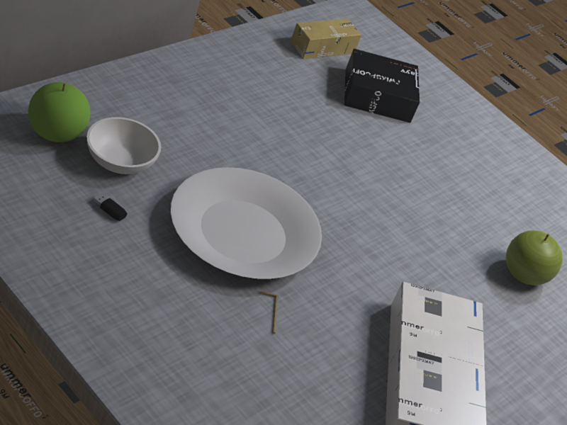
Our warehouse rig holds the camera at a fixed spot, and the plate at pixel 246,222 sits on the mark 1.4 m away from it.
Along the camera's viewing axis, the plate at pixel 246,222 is 1.4 m out.
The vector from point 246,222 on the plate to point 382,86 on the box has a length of 0.35 m.
